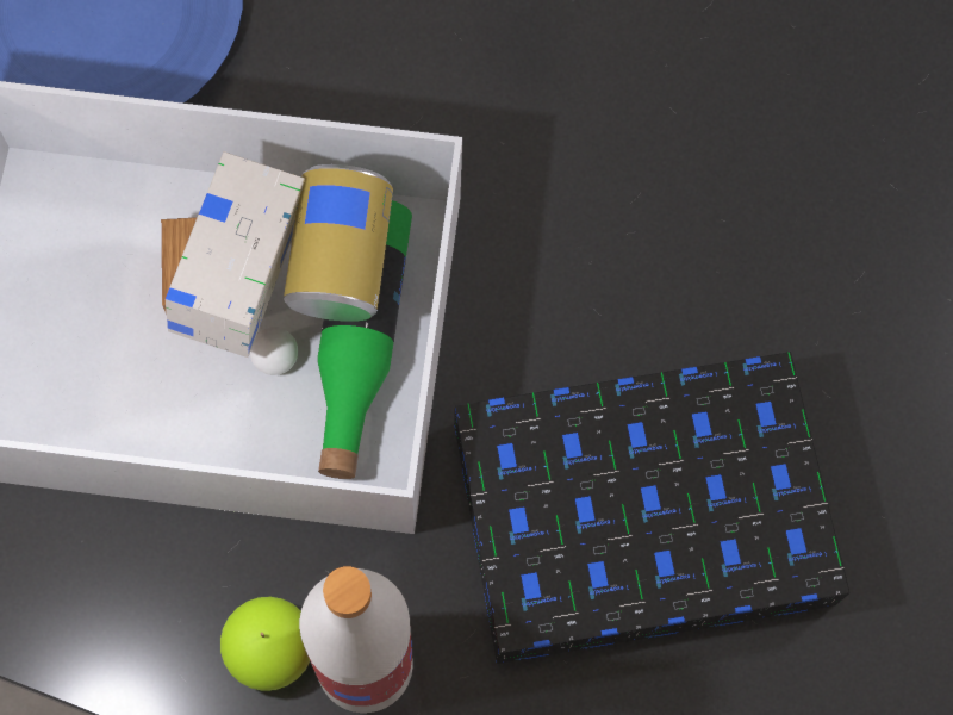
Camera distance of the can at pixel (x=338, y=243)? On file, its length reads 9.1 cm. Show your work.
Physical span = 9.1 cm (from the question)
Endpoints: (328, 318), (349, 166)
Apparent span = √((349 - 328)² + (318 - 166)²) = 153 px
Focal length ≈ 1740 px
Depth = focal length · physical span / apparent span = 1740 · 9.1 / 153 = 103.5 cm
